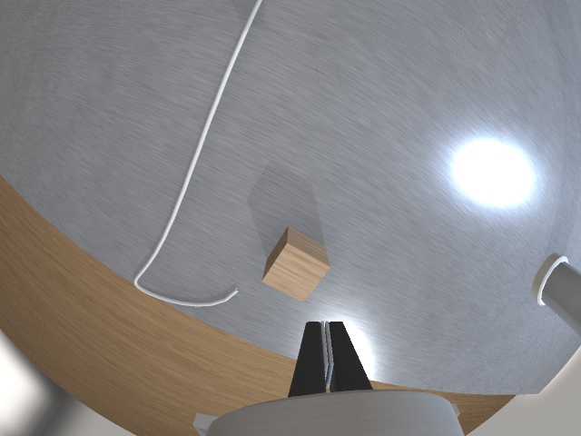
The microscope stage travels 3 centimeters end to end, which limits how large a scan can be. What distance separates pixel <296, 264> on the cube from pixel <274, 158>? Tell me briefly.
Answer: approx 9.1 centimeters
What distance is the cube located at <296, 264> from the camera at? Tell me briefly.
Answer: Depth: 19.7 centimeters.
